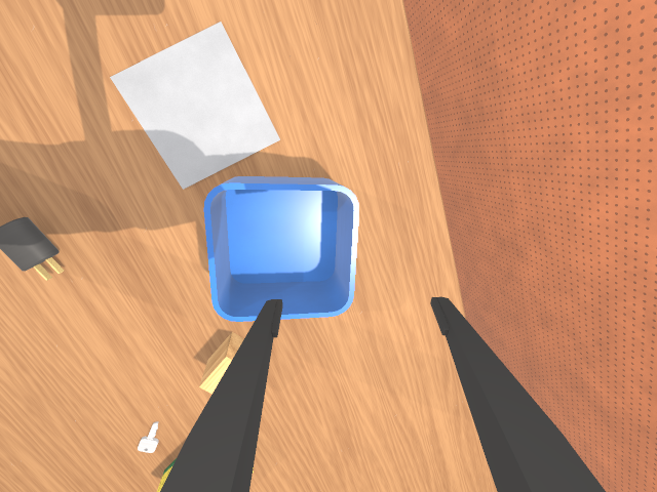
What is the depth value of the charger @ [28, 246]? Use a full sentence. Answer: The charger @ [28, 246] is at a depth of 25.8 centimeters.
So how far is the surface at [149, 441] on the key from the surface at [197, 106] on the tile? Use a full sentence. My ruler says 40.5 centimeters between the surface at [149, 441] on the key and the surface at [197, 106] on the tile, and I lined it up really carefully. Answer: The Euclidean distance from the surface at [149, 441] on the key to the surface at [197, 106] on the tile measures 40.5 centimeters.
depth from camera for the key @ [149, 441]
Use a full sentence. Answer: Measured from the camera, the key @ [149, 441] is 38.1 centimeters away.
